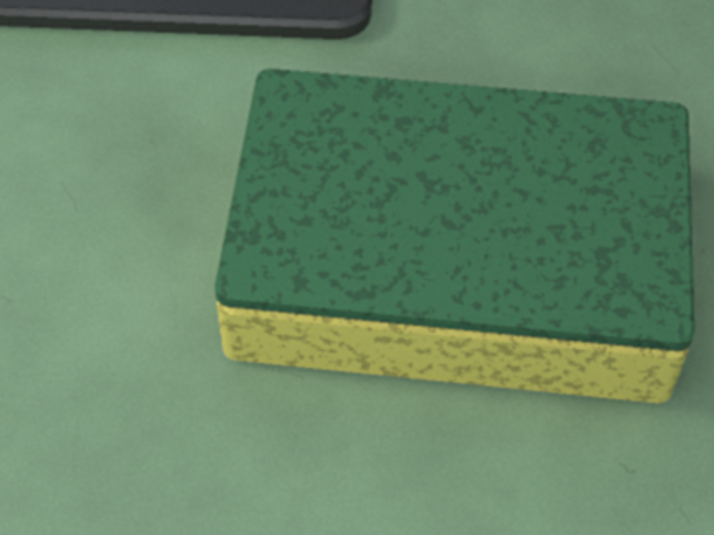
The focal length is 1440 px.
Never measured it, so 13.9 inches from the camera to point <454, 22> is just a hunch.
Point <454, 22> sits 17.3 inches from the camera.
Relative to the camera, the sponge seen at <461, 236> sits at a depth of 13.9 inches.
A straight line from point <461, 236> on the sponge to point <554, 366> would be 1.5 inches long.
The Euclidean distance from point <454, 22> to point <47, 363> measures 6.4 inches.
